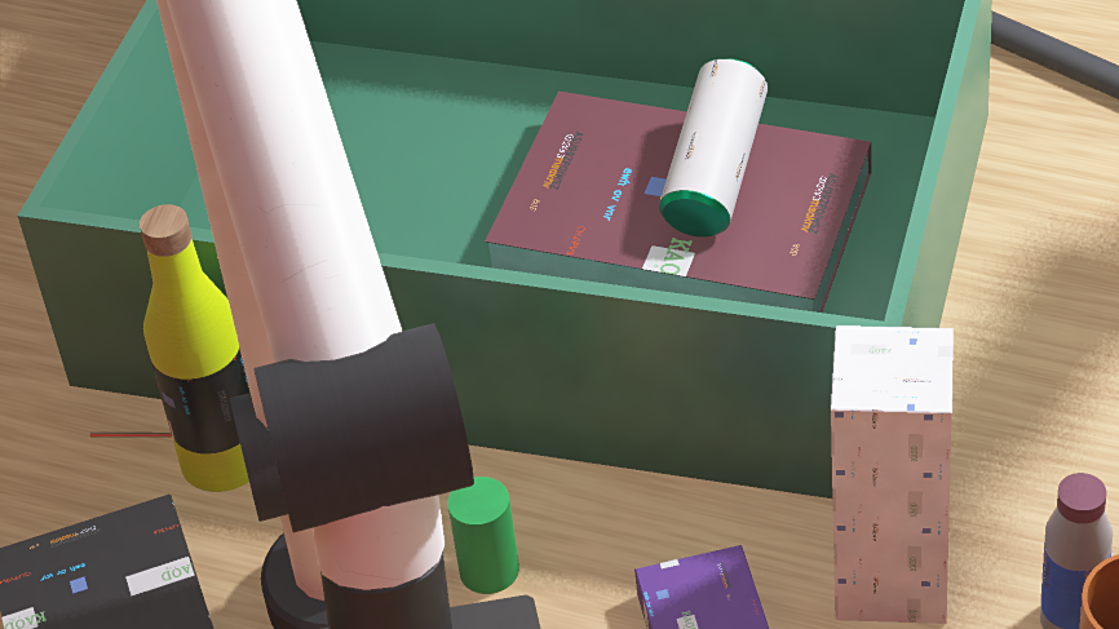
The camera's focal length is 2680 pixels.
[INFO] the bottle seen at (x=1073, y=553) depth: 1.66 m
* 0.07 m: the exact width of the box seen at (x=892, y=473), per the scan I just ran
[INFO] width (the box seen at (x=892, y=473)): 0.07 m
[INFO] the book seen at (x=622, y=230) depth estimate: 1.93 m
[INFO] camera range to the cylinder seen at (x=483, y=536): 1.7 m
